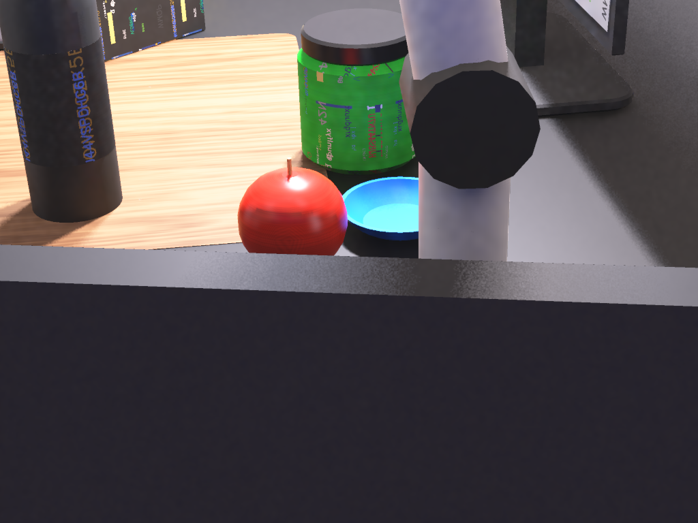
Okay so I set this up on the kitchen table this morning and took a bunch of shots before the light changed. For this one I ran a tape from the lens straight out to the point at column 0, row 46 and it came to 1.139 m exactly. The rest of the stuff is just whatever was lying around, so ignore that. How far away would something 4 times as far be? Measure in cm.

That would be 455.6 cm.

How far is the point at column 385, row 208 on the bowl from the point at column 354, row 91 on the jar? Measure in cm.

Straight-line distance, the point at column 385, row 208 on the bowl to the point at column 354, row 91 on the jar: 8.7 cm.

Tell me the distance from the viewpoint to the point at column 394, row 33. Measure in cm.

The point at column 394, row 33 sits 85 cm from the camera.

